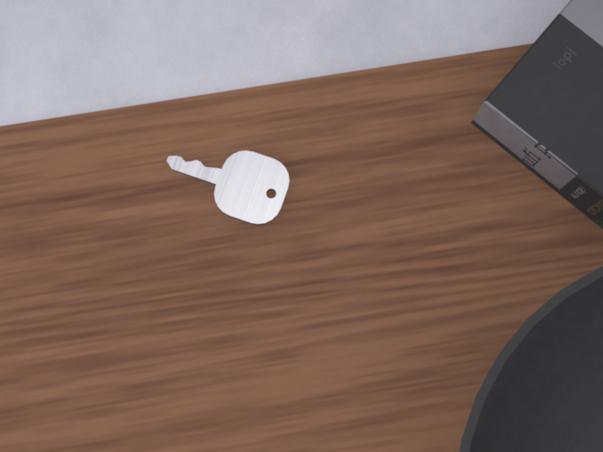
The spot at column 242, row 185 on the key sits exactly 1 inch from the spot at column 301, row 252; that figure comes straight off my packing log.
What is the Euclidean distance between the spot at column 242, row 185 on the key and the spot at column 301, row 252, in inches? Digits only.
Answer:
1
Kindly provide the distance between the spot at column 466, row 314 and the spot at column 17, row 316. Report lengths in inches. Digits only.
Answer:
4.9
